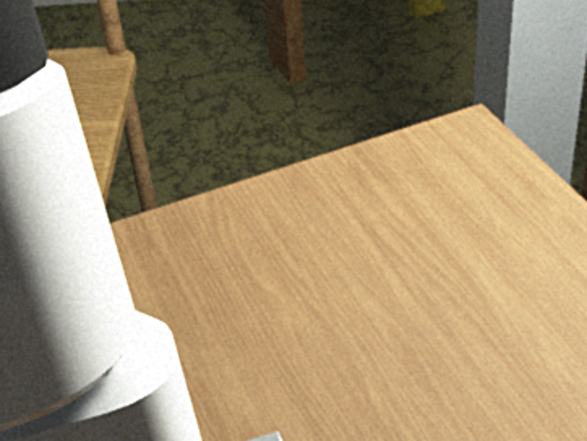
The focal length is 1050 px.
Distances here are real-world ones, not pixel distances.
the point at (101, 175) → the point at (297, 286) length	81.8 centimeters
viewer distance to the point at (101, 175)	137 centimeters
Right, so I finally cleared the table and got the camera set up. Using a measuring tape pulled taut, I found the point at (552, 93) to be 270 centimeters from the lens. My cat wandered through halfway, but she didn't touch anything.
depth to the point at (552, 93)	270 centimeters
